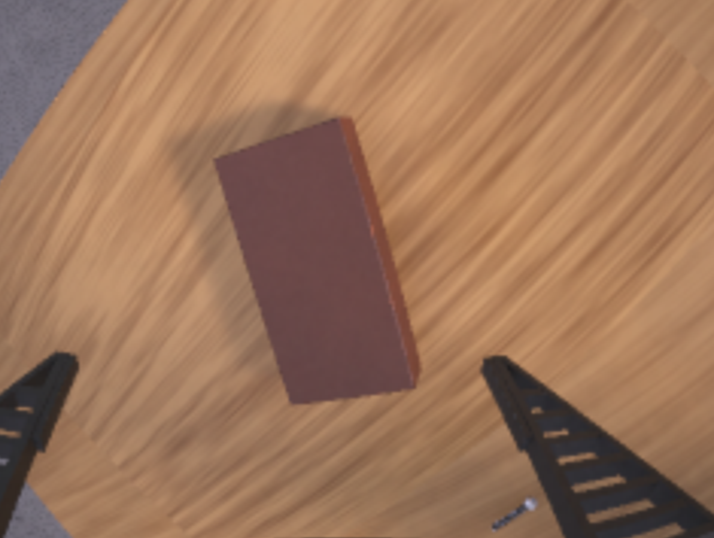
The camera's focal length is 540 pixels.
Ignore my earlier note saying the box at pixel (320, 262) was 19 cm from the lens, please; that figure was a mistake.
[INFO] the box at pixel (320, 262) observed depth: 25.3 cm
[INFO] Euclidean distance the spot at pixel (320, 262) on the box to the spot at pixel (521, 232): 9.7 cm
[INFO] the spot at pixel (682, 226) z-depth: 23.4 cm
